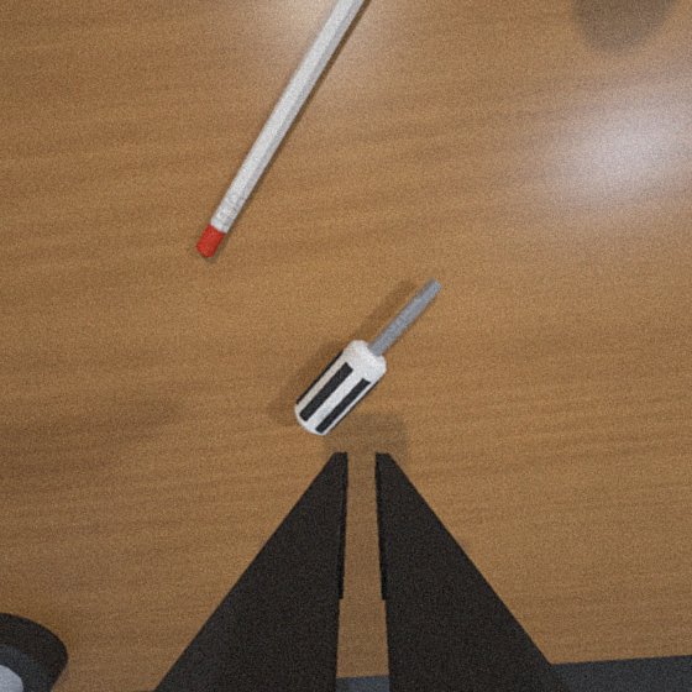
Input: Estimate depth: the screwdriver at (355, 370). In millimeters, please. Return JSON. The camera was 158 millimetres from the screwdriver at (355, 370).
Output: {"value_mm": 158}
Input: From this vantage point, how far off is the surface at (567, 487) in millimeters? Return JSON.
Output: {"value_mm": 214}
